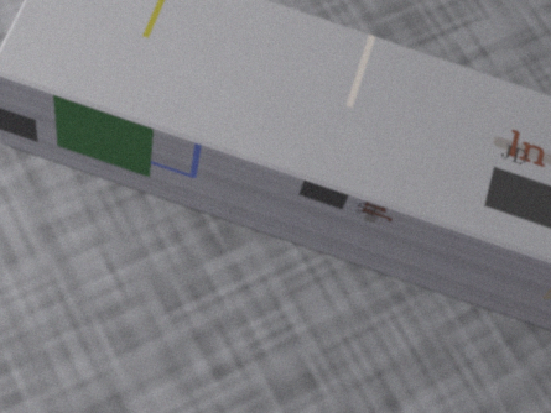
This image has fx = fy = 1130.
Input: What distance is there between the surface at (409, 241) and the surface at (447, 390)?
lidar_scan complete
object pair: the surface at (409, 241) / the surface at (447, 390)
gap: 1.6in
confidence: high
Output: 1.6in.
